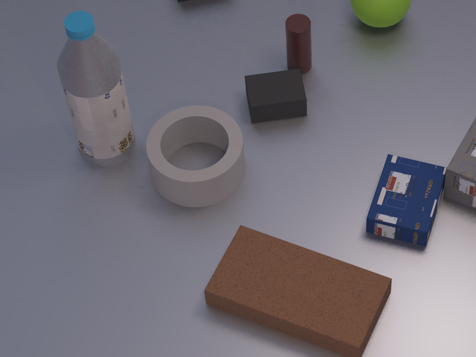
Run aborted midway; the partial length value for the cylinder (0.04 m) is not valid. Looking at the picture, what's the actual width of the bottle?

Around 0.06 m, I'd say.

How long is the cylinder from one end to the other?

Maybe 0.07 m.

